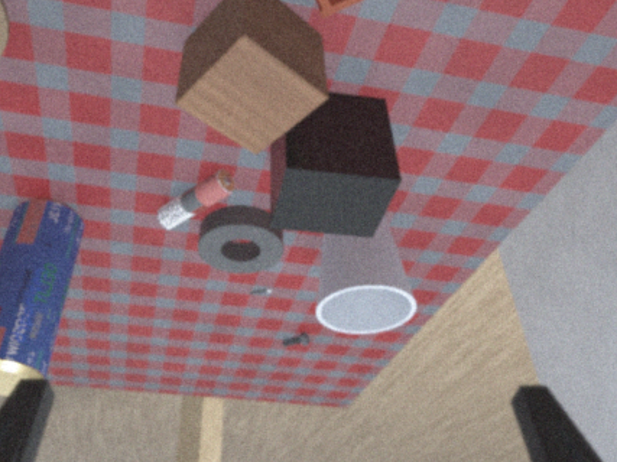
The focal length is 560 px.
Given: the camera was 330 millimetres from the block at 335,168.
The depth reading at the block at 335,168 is 330 millimetres.
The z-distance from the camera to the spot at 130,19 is 320 millimetres.
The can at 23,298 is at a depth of 388 millimetres.
